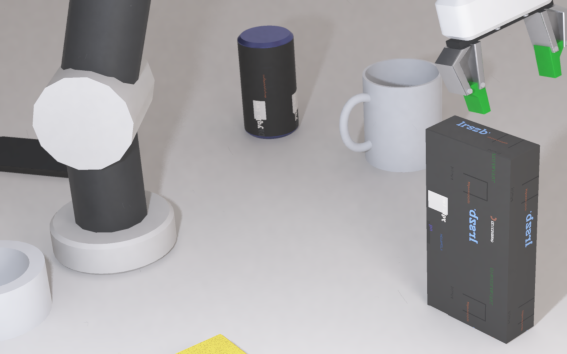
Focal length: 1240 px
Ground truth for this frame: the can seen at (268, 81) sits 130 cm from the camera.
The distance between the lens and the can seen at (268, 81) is 130 cm.
